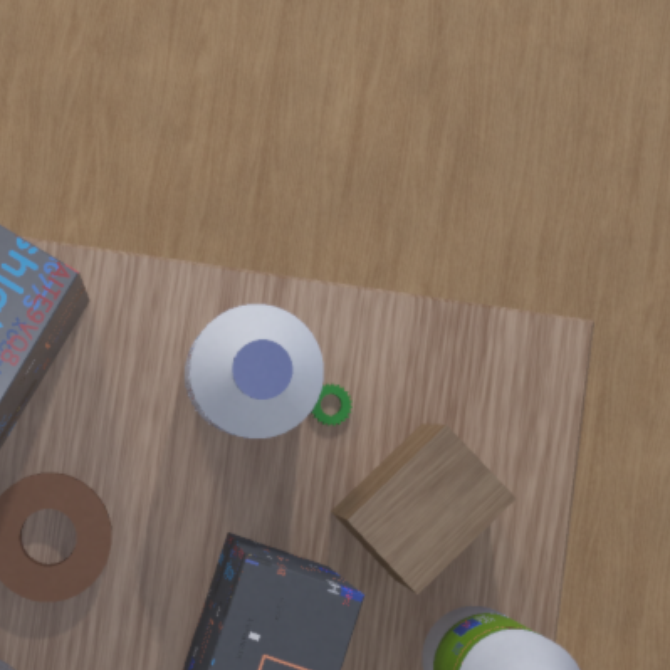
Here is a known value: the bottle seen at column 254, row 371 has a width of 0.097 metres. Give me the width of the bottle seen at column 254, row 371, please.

0.097 metres.

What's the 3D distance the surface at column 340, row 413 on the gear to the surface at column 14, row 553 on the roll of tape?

0.273 metres.

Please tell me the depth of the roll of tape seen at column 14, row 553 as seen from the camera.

1.427 metres.

